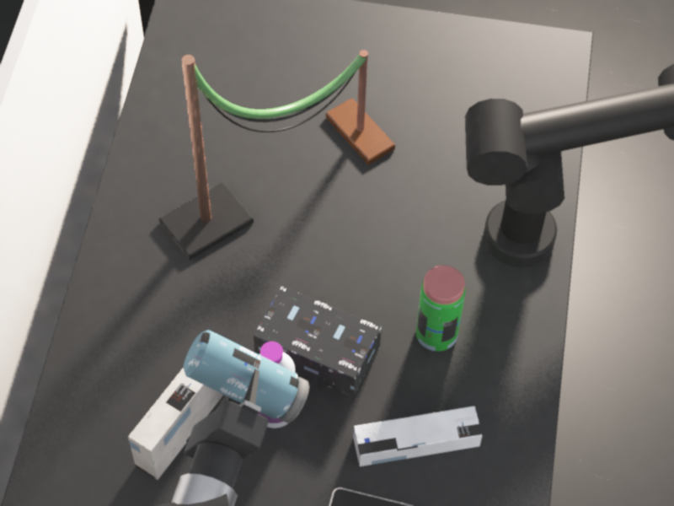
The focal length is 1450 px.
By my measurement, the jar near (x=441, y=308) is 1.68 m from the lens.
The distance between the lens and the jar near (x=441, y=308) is 1.68 m.
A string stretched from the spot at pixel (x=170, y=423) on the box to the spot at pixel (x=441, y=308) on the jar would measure 0.34 m.
